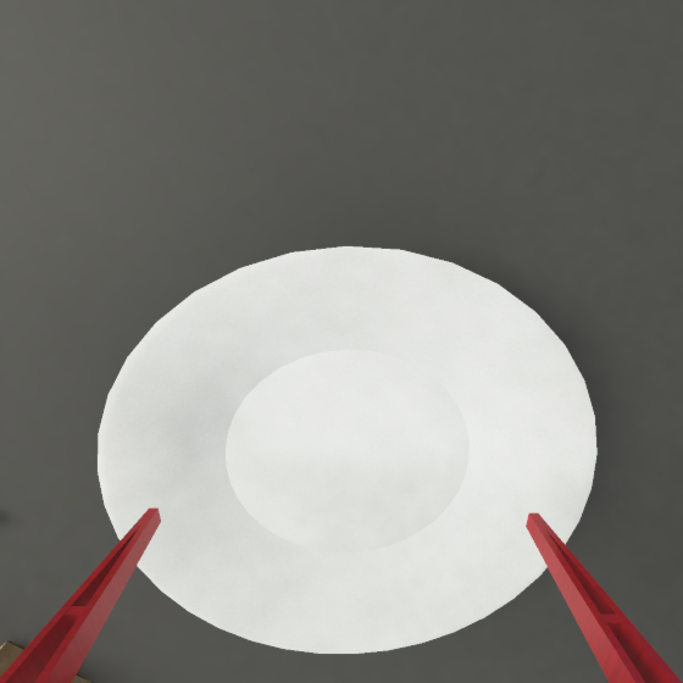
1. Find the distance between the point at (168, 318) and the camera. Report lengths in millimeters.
106 mm
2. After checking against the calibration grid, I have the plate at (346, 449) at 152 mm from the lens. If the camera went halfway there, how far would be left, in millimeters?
76 mm
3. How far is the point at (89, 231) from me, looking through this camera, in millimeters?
124 mm
